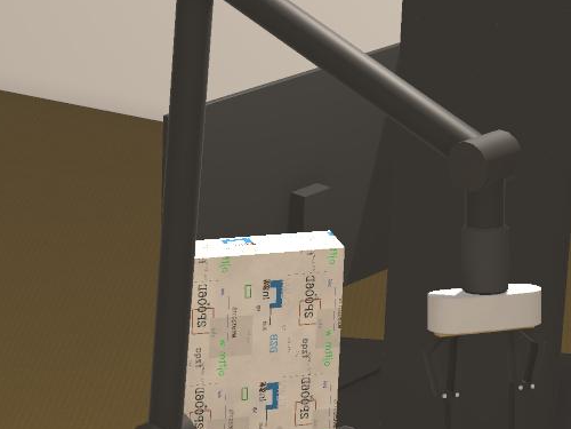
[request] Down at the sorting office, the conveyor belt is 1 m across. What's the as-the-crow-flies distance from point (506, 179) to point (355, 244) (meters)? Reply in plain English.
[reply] Measured in 3D, the distance from point (506, 179) to point (355, 244) is 0.89 m.
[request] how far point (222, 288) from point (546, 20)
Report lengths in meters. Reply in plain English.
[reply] The direct distance between point (222, 288) and point (546, 20) works out to 0.52 m.
